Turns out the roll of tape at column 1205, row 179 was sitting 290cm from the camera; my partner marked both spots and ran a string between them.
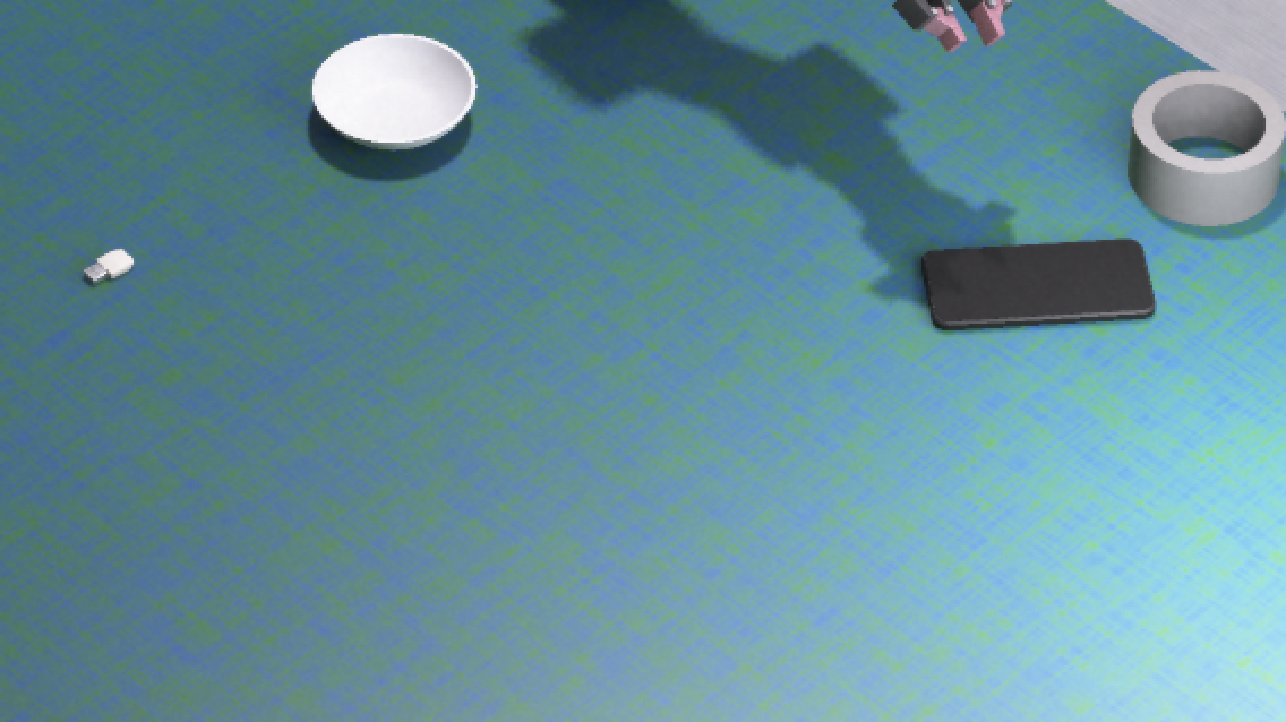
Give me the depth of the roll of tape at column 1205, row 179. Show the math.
Depth: about 290.0 cm (as stated)
There's nothing to calculate: the depth is 290.0 cm.
